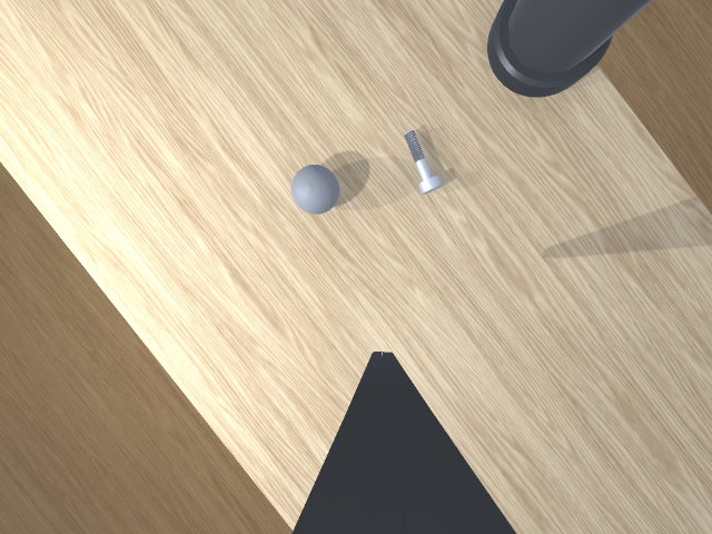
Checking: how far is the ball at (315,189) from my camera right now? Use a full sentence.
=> The ball at (315,189) sits 9.7 in from the camera.
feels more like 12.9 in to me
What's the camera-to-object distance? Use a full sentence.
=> The camera is separated from the ball at (315,189) by 9.7 in.
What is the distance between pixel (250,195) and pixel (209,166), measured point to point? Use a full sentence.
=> Pixel (250,195) and pixel (209,166) are 2 in apart.
